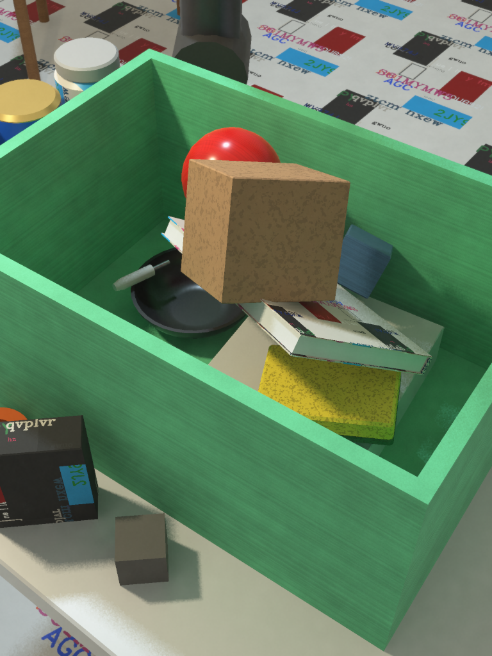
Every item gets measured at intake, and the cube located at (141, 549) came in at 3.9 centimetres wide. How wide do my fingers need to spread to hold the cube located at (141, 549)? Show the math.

Real size ≈ 3.9 cm (from the question)
Answer: 3.9 cm
